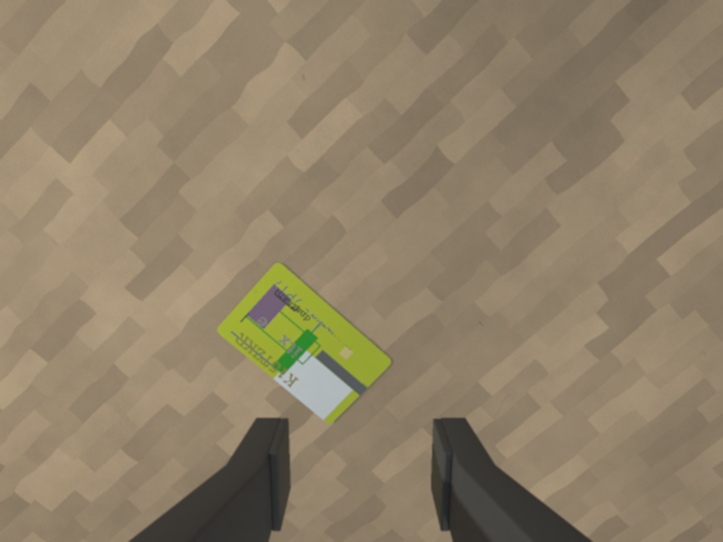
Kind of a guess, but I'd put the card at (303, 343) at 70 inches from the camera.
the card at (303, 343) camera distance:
9.6 inches
